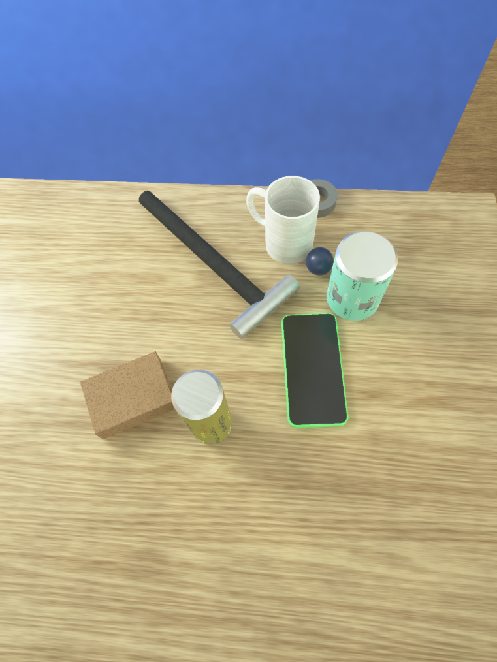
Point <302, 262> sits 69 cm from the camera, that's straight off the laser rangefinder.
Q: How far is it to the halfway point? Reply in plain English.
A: That would be 34.5 cm.
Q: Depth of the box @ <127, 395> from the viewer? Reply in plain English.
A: The box @ <127, 395> sits 58.2 cm from the camera.
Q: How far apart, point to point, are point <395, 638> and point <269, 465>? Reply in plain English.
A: Going straight from point <395, 638> to point <269, 465> covers 22.1 cm.
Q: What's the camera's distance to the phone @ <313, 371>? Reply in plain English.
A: The range from the camera to the phone @ <313, 371> is 60.9 cm.
